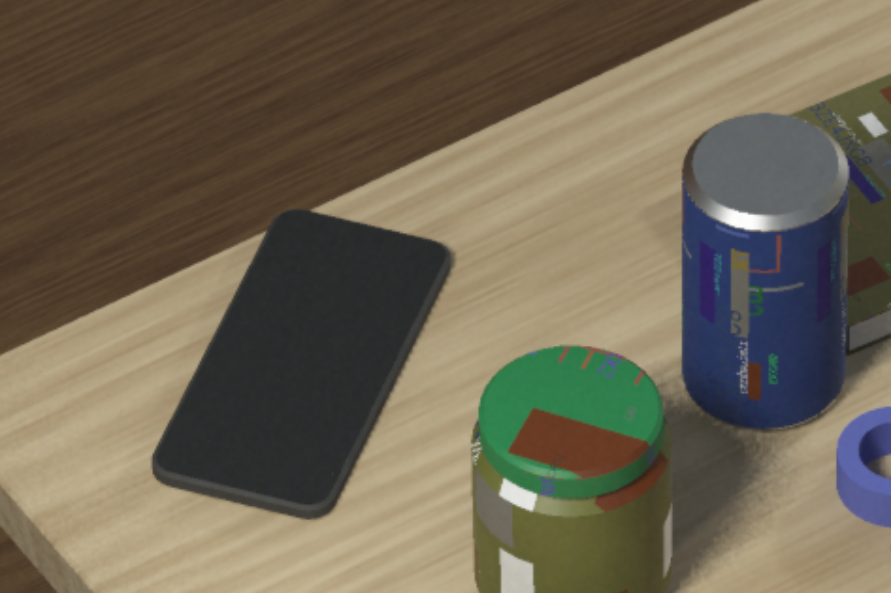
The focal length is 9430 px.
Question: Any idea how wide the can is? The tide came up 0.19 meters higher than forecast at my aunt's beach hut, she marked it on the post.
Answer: About 0.07 meters.

